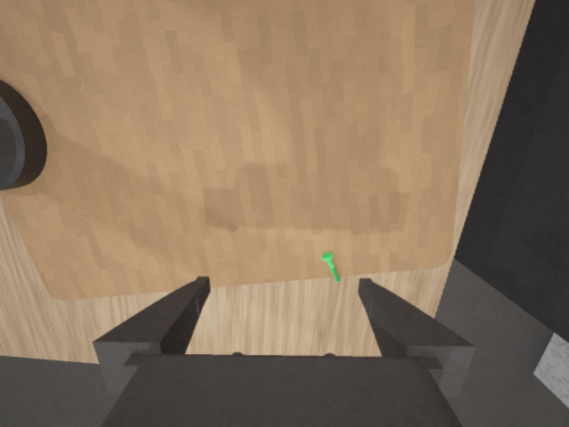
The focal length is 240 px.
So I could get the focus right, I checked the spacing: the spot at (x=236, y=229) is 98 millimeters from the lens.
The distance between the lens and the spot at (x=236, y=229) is 98 millimeters.
